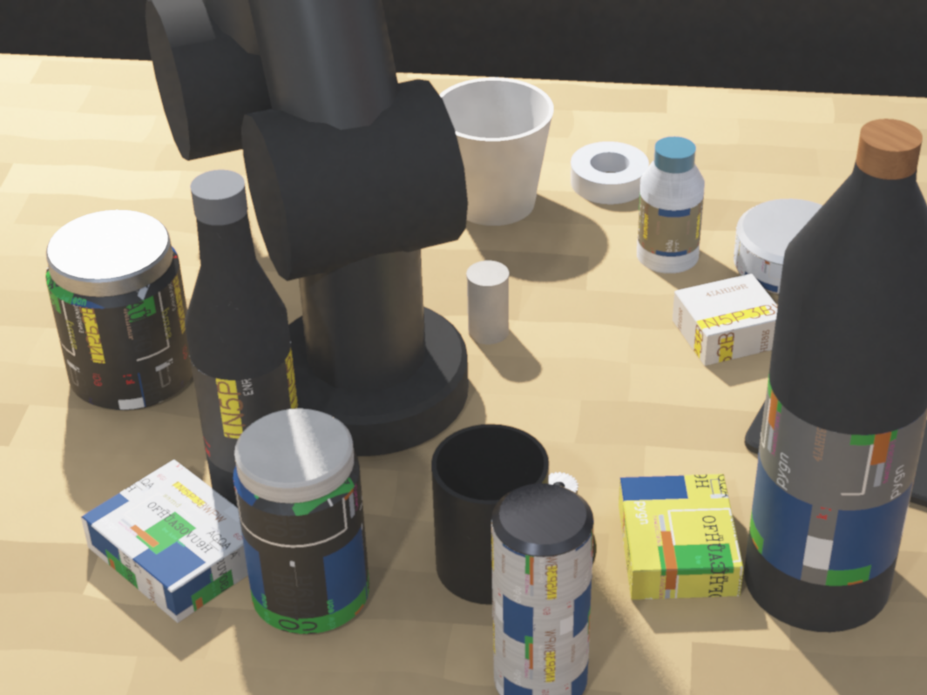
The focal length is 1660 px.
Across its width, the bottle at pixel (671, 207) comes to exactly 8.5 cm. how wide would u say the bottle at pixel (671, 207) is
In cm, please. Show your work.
Actual size ≈ 8.5 cm, as given
Answer: 8.5 cm
